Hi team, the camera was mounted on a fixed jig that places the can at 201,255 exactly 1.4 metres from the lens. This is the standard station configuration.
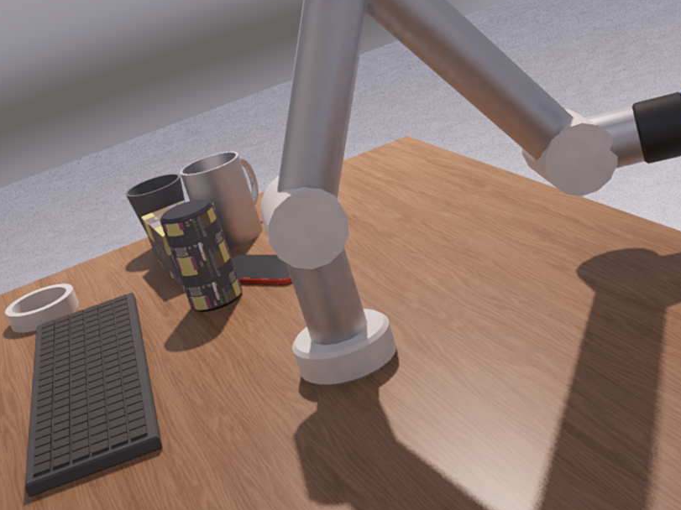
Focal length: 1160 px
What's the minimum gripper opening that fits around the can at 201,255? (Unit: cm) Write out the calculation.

Depth = 140.0 cm (given)
Opposite edges: (176, 264), (227, 247)
Apparent size = √((227 − 176)² + (264 − 247)²) = 54 px
Actual size = depth × apparent size ÷ focal length = 140.0 × 54 ÷ 1160 = 6.5 cm
